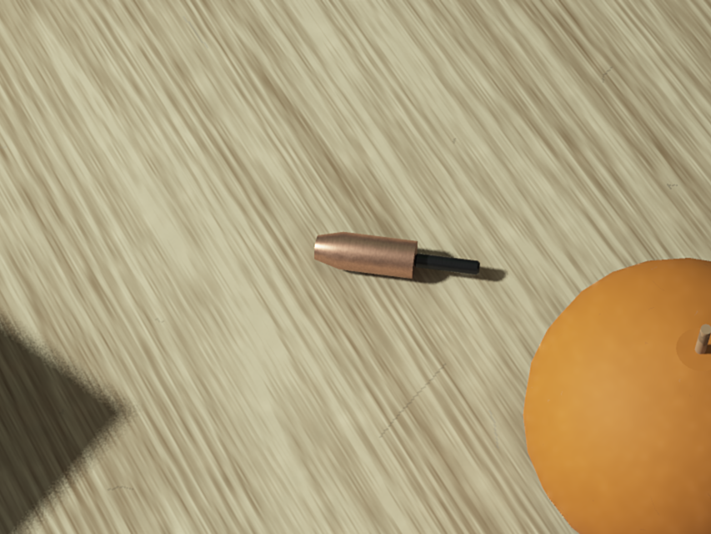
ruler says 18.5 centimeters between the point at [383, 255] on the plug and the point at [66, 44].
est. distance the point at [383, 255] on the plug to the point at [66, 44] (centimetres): 18.5
